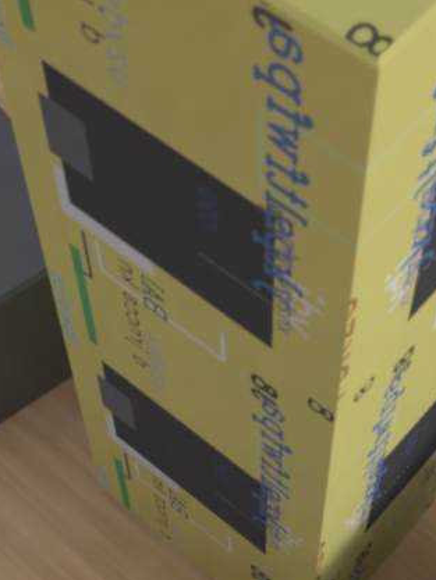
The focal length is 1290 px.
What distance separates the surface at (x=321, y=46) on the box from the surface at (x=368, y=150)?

Approximately 1.4 cm.

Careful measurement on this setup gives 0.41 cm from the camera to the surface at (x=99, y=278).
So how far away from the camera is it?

0.41 cm can't be right. It looks like about 22.9 cm.

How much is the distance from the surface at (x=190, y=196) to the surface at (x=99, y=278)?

It's about 5.1 cm.

